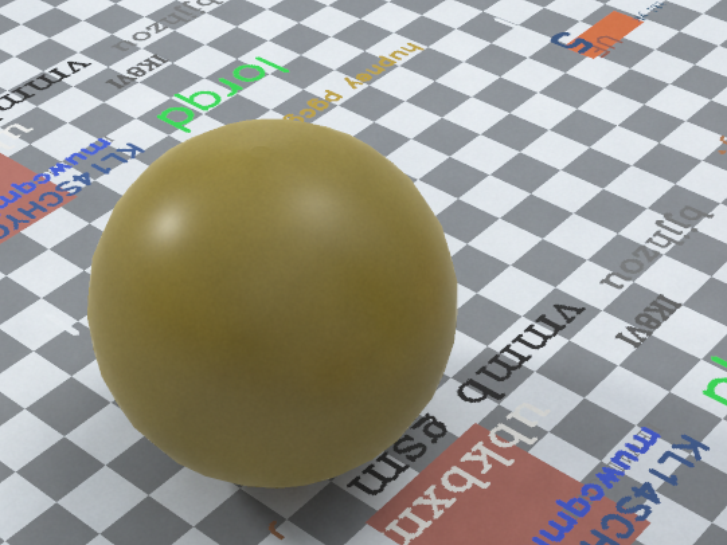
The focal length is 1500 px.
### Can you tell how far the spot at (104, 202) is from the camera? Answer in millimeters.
386 millimeters or so.

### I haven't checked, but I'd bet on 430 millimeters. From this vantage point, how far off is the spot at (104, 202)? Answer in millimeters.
It's 386 millimeters away.

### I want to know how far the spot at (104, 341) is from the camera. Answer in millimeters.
Depth: 279 millimeters.

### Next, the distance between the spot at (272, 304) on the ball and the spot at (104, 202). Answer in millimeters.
137 millimeters

